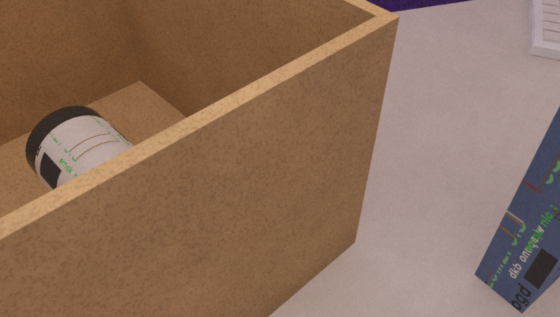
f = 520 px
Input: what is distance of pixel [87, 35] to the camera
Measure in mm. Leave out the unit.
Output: 412
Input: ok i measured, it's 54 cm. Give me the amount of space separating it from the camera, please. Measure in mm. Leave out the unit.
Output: 540
